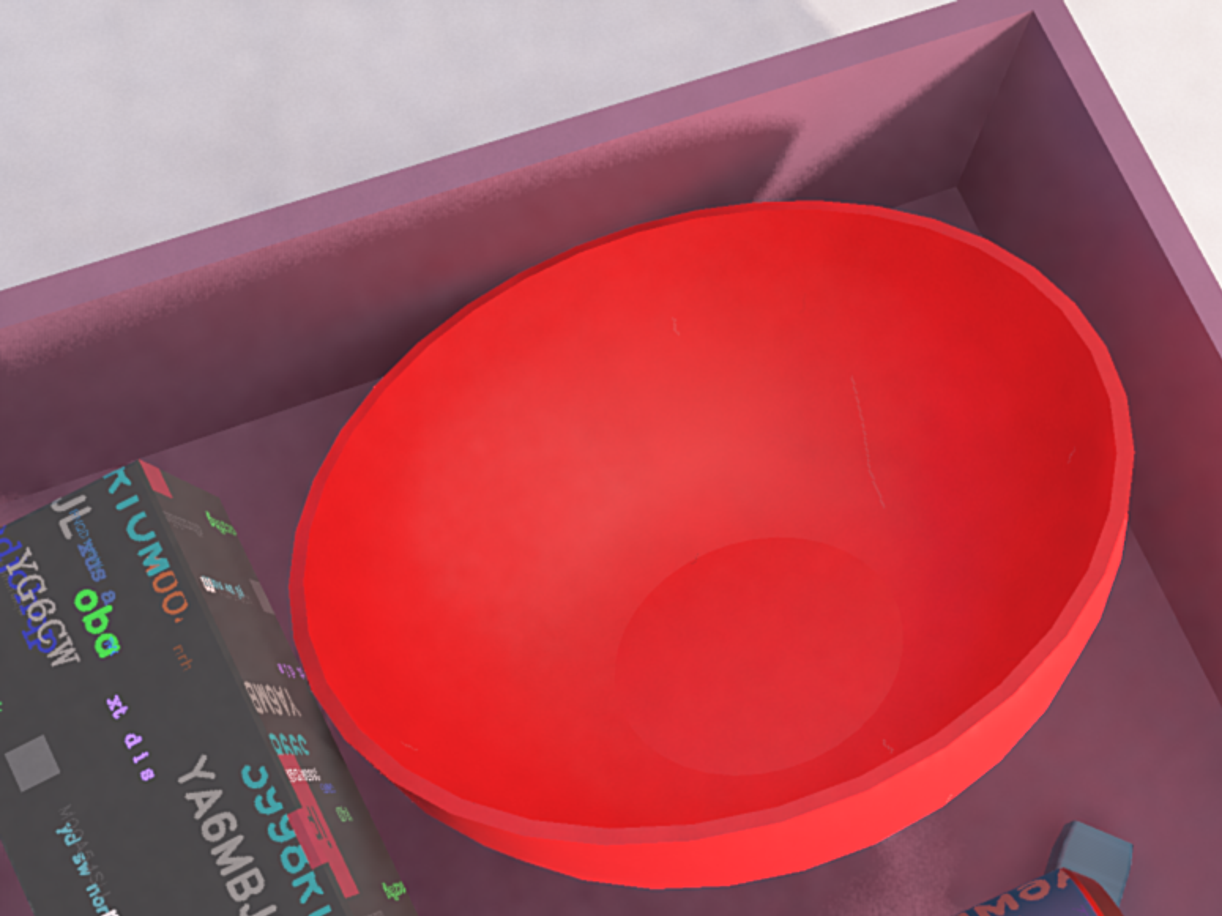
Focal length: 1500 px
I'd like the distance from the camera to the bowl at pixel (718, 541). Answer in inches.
It's 13.9 inches away.
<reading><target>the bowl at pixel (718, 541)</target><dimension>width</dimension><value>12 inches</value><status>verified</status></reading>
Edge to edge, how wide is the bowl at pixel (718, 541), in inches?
It's 12 inches.
